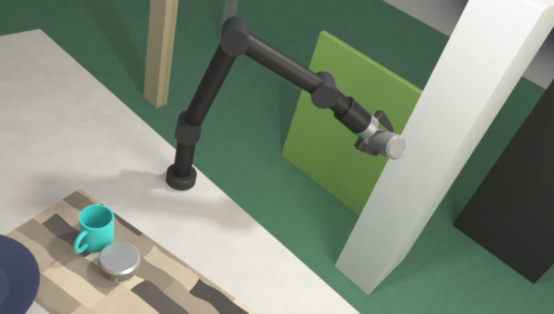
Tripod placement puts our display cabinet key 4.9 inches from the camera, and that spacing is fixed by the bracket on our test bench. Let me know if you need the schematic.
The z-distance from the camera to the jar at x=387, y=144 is 46.5 inches.
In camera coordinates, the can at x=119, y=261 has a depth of 40.5 inches.
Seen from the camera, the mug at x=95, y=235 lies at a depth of 40.8 inches.
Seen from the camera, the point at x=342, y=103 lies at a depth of 44 inches.
